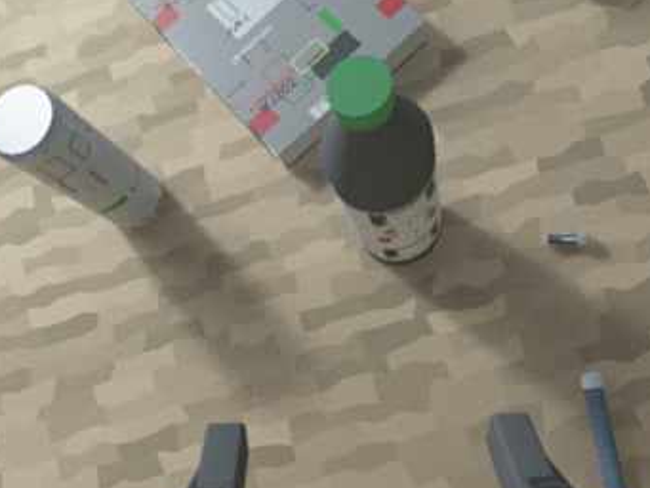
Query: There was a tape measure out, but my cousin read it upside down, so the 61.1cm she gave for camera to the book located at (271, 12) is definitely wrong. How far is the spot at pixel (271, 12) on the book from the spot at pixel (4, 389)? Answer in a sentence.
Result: That's roughly 38.3cm.
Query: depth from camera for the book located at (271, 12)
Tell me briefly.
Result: Somewhere near 49.2cm.
